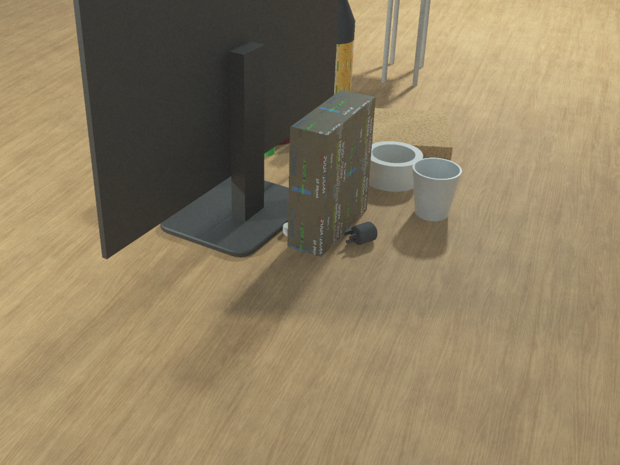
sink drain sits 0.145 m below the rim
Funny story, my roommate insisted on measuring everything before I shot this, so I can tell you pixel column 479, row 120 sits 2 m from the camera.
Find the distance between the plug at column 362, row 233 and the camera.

approx. 1.467 m

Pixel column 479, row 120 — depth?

2 m

